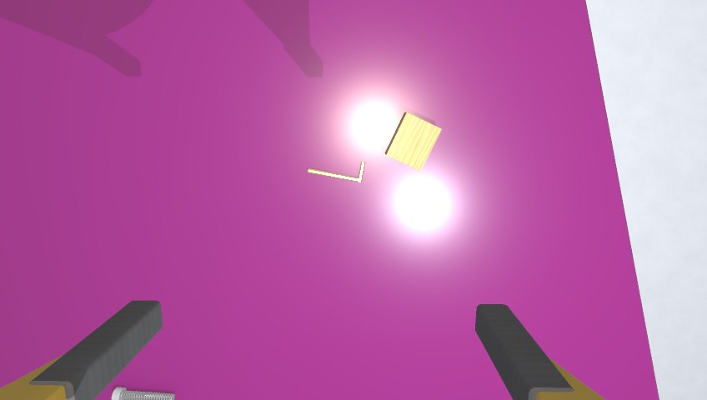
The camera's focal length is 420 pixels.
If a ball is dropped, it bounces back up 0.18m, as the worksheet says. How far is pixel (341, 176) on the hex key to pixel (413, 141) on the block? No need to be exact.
Just about 0.06m.

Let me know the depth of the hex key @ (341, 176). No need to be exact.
Around 0.33m.

